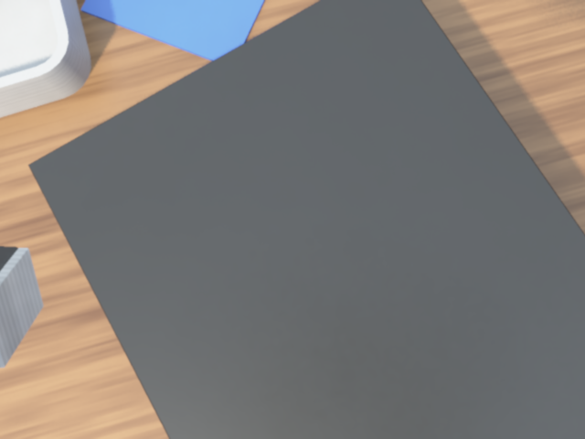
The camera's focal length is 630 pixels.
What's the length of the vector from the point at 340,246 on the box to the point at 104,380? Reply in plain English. Just about 0.139m.
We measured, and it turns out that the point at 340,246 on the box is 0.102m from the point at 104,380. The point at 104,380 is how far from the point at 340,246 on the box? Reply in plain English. Straight line: 0.102m.
